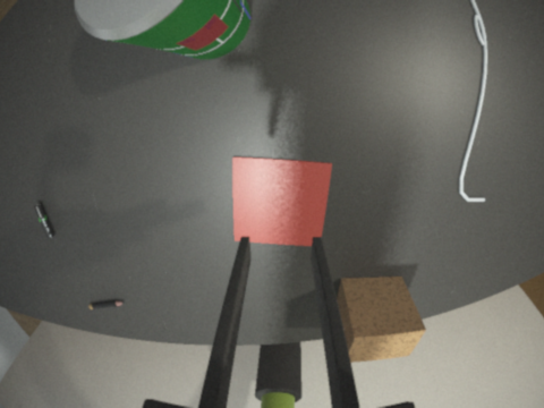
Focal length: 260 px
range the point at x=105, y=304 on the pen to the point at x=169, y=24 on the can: 391 mm
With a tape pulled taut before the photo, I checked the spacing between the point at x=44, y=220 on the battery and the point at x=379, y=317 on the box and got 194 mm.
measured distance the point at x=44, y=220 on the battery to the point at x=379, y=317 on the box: 194 mm
